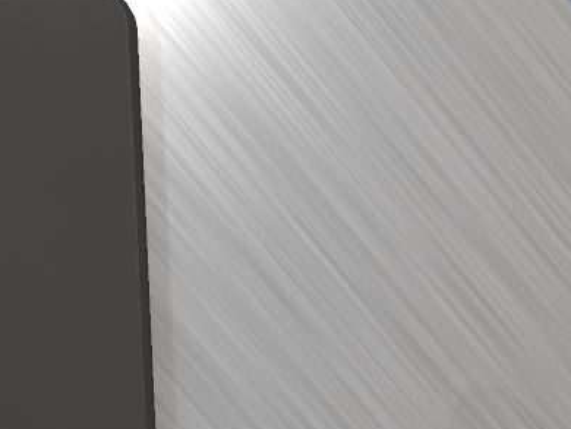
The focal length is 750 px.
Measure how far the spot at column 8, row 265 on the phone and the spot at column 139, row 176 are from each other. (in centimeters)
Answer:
4.1 cm
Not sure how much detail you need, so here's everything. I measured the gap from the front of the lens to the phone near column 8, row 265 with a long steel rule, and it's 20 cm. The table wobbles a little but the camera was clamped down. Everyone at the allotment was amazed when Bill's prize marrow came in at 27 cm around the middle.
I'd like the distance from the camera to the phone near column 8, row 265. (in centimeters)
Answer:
20 cm
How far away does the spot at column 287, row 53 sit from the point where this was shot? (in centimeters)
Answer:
21.1 cm
